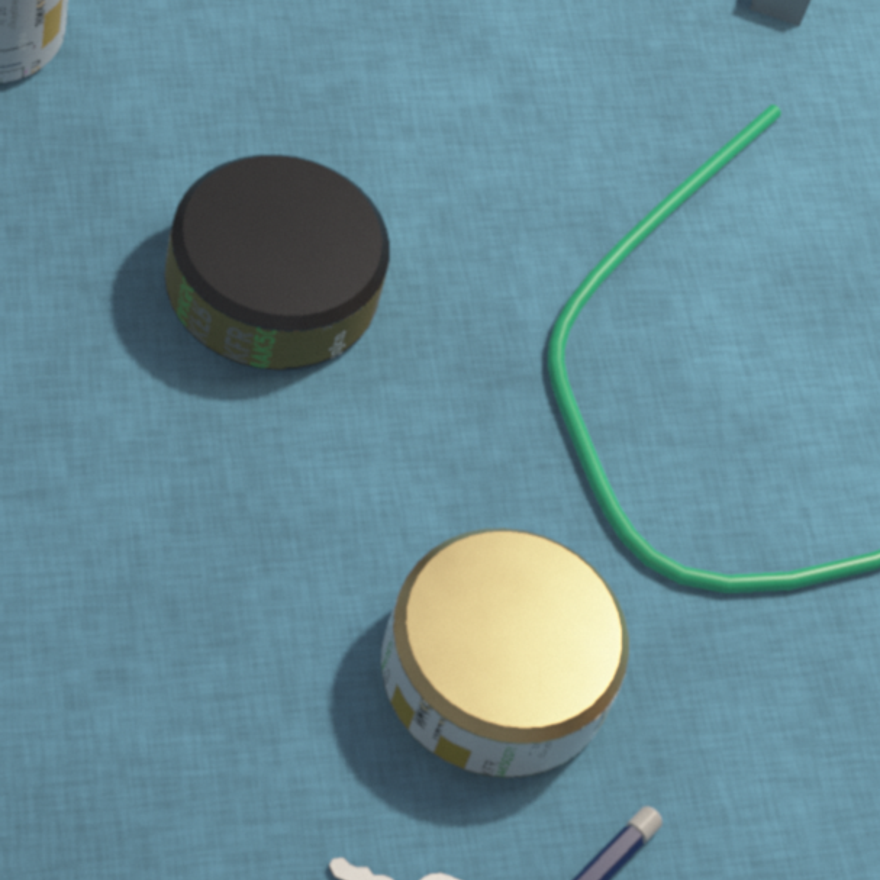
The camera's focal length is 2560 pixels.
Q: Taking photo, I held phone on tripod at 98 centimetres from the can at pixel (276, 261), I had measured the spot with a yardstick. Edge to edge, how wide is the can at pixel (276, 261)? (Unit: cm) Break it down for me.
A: Depth = 98.0 cm (as stated)
Opposite edges: (170, 235), (382, 288)
Size in the image = sqrt((382 - 170)^2 + (288 - 235)^2) = 219 px
Physical size = depth * size in the image / focal length = 98.0 * 219 / 2560 = 8.4 cm
